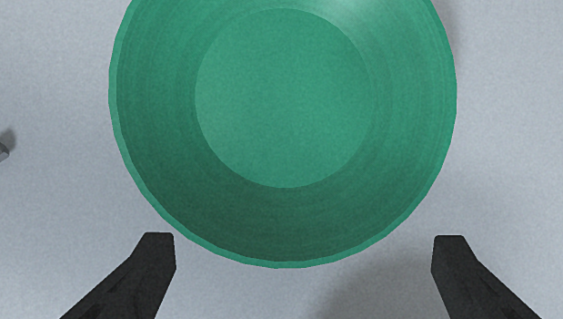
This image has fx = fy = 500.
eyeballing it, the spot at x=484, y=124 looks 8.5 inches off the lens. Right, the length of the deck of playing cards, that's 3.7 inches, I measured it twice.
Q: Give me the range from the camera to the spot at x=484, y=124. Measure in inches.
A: around 9.5 inches
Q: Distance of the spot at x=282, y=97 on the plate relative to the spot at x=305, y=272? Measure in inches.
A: around 3.2 inches
